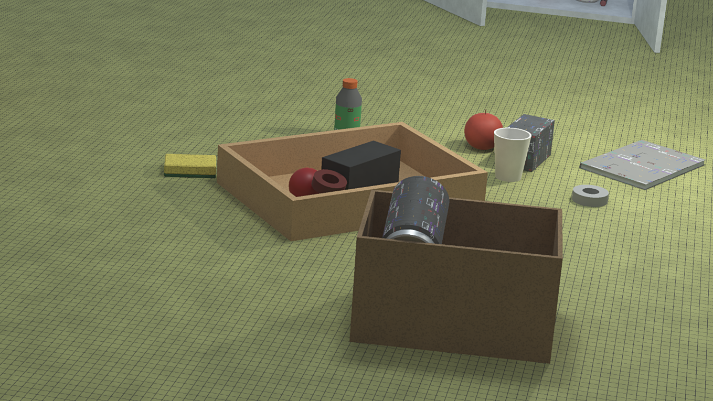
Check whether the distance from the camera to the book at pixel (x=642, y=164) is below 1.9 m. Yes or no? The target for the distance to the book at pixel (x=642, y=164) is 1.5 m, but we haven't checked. No.
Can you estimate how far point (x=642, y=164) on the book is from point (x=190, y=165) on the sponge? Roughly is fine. 0.9 m.
